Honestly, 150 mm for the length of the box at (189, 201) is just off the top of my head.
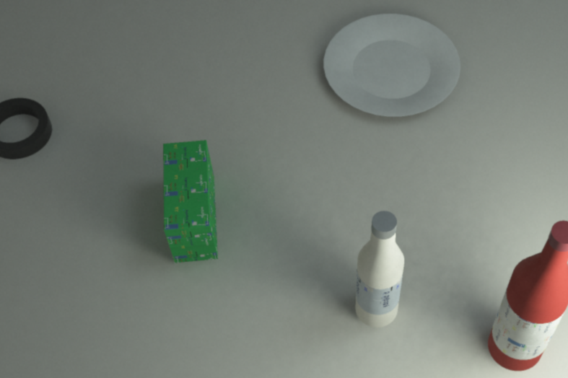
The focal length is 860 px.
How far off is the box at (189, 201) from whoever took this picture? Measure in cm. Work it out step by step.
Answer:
True size ≈ 17.3 cm
Endpoints: (186, 141), (191, 260)
Size in pixels = √((191 - 186)² + (260 - 141)²) = 119 px
Distance = focal length × true size / size in pixels = 860 × 17.3 / 119 = 125.0 cm
